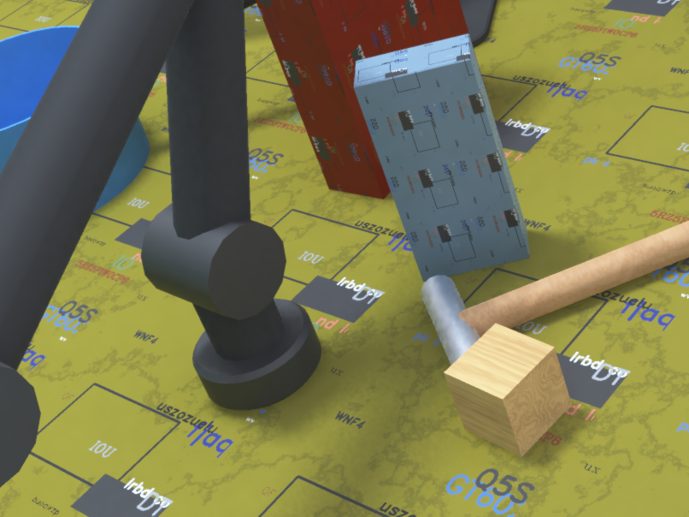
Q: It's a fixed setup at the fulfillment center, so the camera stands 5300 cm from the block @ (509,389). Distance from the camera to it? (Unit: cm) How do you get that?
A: 5300 cm can't be right, so I'll go by the picture.
True size ≈ 7.5 cm
Opposite edges: (468, 348), (550, 426)
Apparent size = √((550 − 468)² + (426 − 348)²) = 113 px
Focal length ≈ 1400 px
Distance from the camera = focal length × true size ÷ apparent size = 1400 × 7.5 ÷ 113 = 92.9 cm
